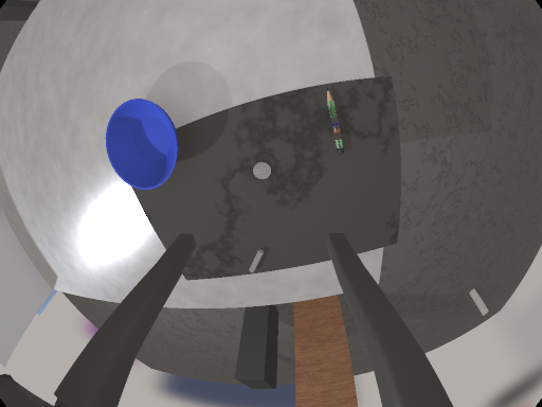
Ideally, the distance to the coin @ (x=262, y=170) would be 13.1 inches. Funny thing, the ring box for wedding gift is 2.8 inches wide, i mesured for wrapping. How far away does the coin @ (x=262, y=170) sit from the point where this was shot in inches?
10.5
